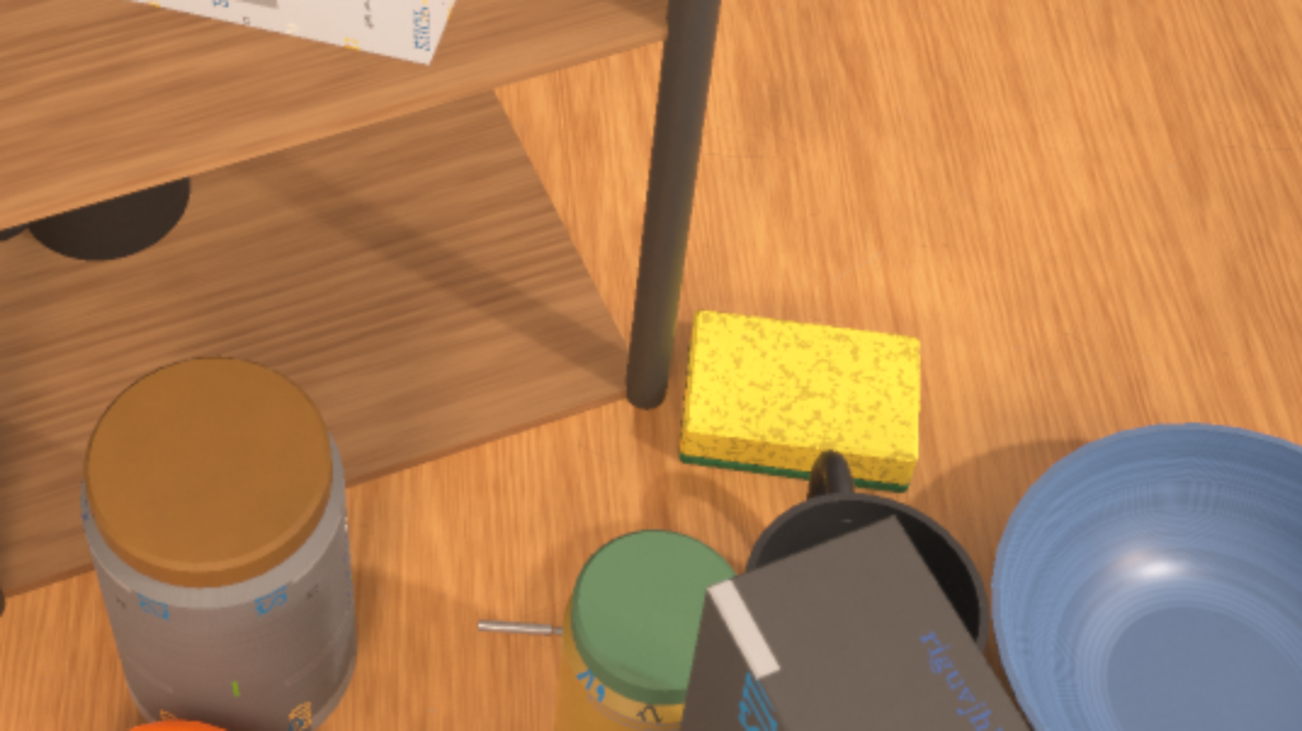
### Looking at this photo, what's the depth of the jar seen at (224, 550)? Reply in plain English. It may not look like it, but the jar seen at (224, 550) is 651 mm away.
The camera is 651 mm from the jar seen at (224, 550).

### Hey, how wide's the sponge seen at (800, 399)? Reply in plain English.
63 mm wide.

